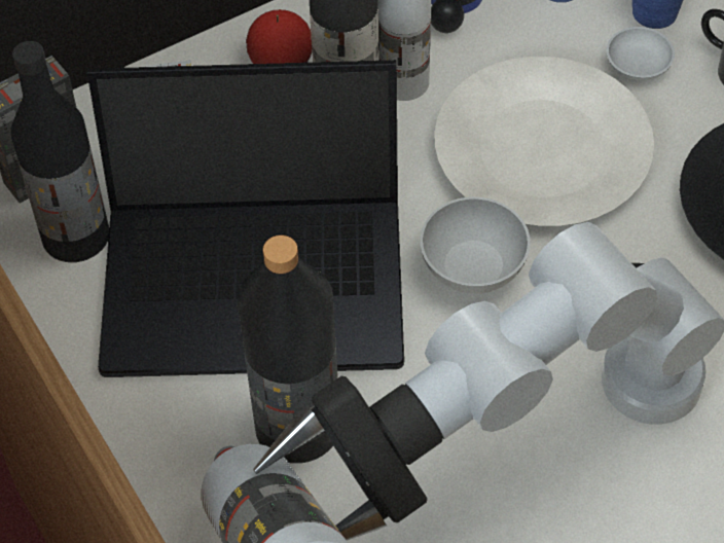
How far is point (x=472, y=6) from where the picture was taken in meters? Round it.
2.1 m, roughly.
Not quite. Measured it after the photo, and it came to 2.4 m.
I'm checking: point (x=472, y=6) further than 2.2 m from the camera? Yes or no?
Yes.
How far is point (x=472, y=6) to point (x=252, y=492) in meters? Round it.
I get 1 m.
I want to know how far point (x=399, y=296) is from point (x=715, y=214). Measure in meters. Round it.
It comes to 0.4 m.
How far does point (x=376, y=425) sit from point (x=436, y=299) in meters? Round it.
0.4 m
